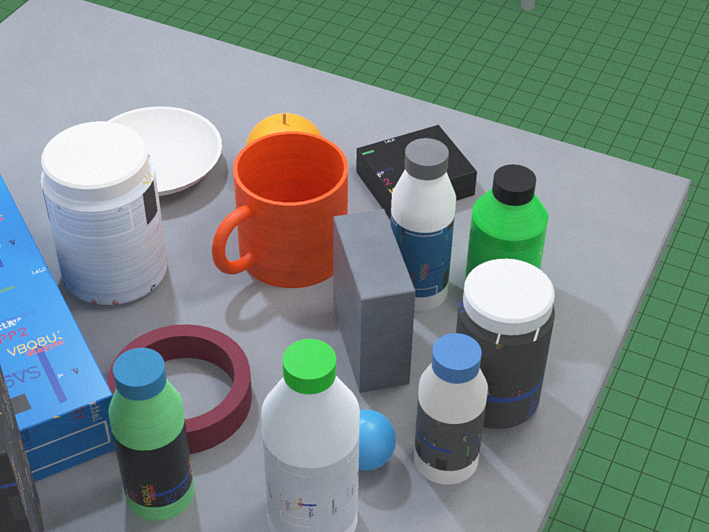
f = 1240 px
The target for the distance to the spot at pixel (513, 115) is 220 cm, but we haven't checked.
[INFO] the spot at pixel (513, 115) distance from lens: 225.4 cm
